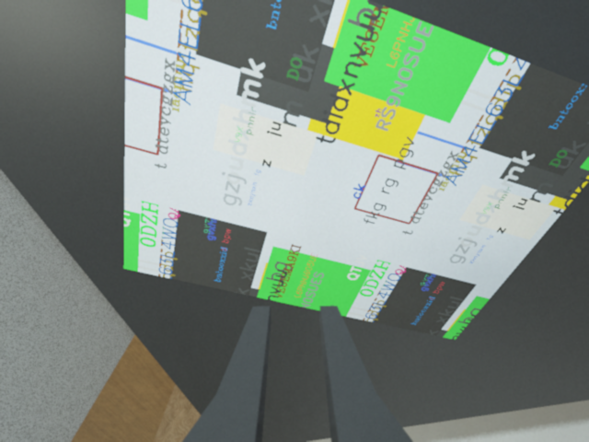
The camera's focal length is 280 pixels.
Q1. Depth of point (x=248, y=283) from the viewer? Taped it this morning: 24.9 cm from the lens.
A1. 24.9 cm.

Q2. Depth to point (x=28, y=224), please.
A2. That's 51.7 cm.

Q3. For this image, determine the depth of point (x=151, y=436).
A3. It's 212.5 cm away.

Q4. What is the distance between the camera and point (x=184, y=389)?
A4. 32.6 cm.

